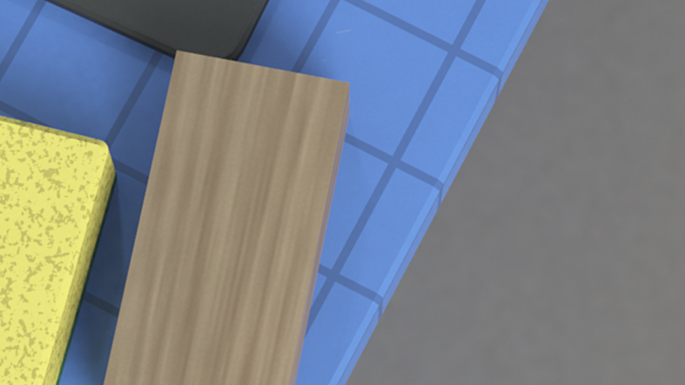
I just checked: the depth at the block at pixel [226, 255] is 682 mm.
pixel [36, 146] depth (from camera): 688 mm
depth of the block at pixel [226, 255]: 682 mm
